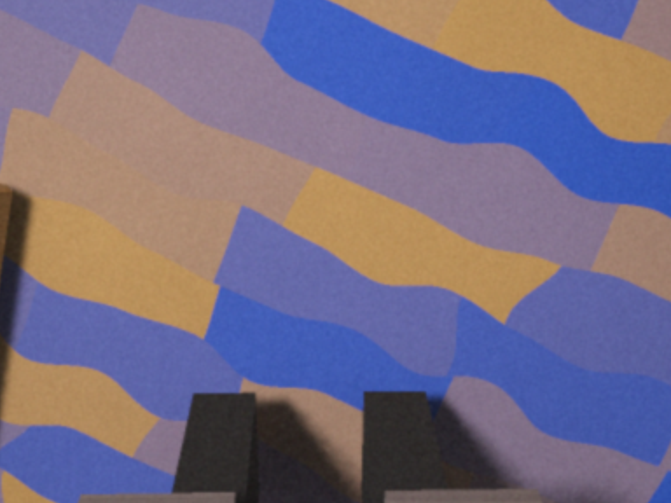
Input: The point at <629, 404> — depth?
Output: It's about 148 mm away.
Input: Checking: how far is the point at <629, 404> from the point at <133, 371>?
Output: Close to 88 mm.
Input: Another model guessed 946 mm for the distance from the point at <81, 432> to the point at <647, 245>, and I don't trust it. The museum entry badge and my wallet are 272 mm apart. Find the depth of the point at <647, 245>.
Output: Somewhere near 144 mm.
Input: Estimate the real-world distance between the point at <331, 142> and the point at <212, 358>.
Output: The distance is about 44 mm.
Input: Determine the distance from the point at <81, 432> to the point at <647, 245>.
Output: About 105 mm.
